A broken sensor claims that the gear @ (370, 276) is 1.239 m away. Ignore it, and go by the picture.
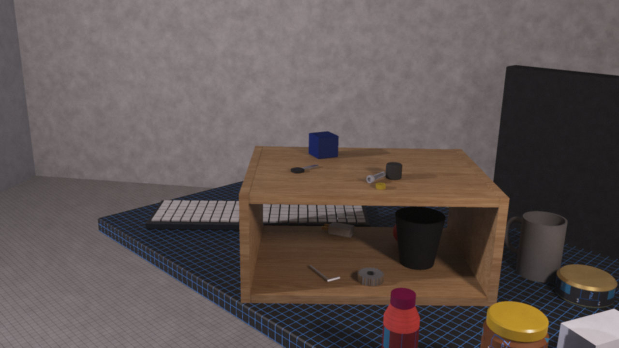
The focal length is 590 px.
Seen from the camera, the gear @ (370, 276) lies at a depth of 0.909 m.
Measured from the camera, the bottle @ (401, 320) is 0.695 m away.
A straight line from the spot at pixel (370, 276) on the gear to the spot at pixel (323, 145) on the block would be 0.238 m long.
